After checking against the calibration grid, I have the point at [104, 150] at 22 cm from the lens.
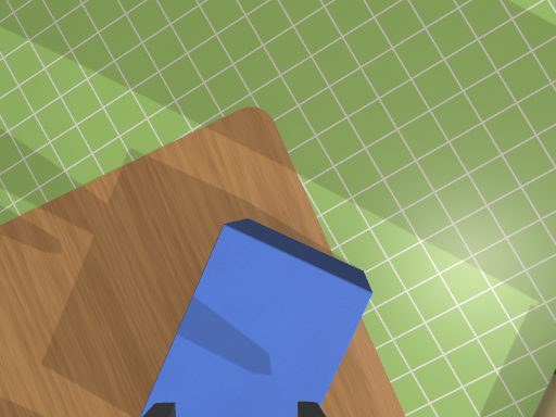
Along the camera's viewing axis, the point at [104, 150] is 22 cm out.
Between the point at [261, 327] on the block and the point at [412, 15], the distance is 15 cm.
